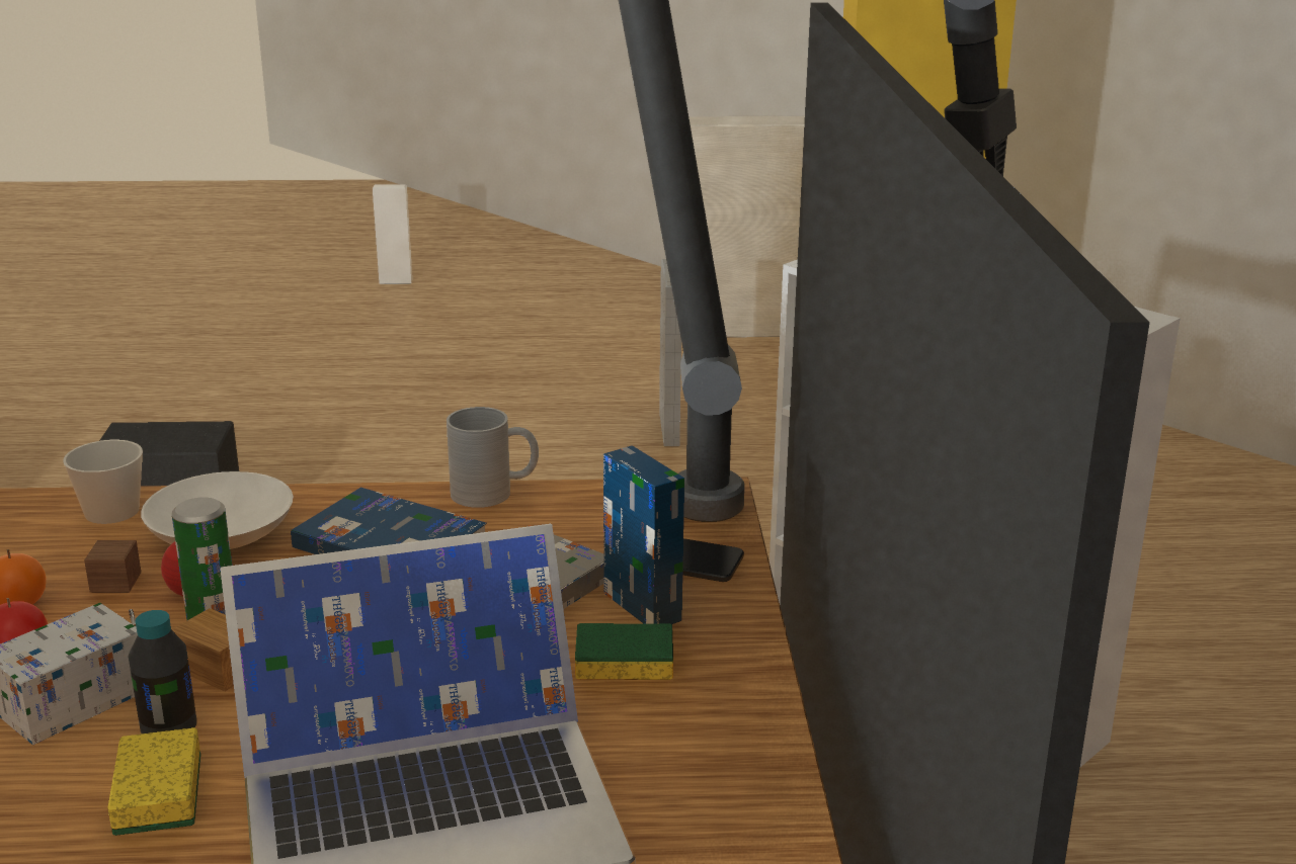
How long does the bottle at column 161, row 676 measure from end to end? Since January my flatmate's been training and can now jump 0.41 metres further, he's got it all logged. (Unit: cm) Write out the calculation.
Depth ≈ 137.4 cm
Edges: (151, 610), (168, 729)
Span in pixels = sqrt((168 - 151)^2 + (729 - 610)^2) = 120 px
Focal length ≈ 1490 px
Physical span = depth * span in pixels / focal length = 137.4 * 120 / 1490 = 11.1 cm
